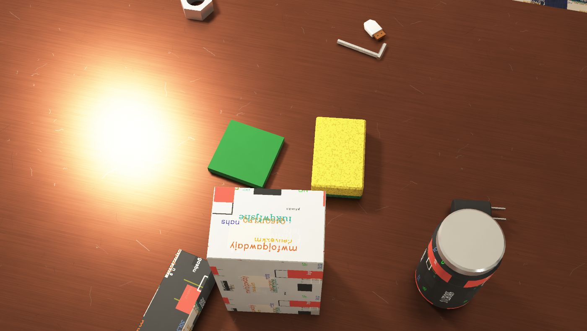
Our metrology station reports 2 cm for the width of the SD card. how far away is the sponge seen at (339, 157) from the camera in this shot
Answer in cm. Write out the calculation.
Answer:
Actual size ≈ 5.9 cm
Edge pixels: (313, 155), (364, 159)
Apparent size = √((364 - 313)² + (159 - 155)²) = 51 px
Focal length ≈ 680 px
Depth = focal length × actual size / apparent size = 680 × 5.9 / 51 = 78.7 cm
